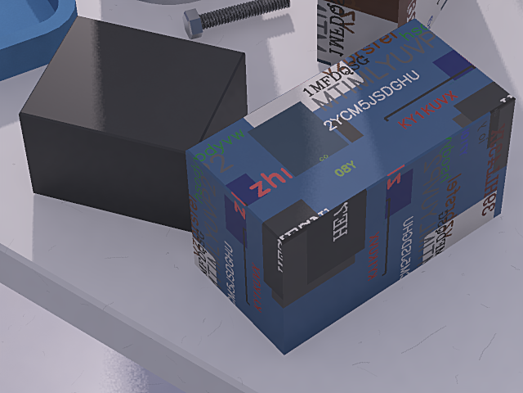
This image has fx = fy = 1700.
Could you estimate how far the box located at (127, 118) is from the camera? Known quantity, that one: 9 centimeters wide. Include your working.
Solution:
Physical span ~ 9.0 cm (from the question)
Opposite edges: (29, 95), (203, 139)
Apparent span = sqrt((203 - 29)**2 + (139 - 95)**2) = 179 px
Depth = focal length * physical span / apparent span = 1700 * 9.0 / 179 = 85.5 cm
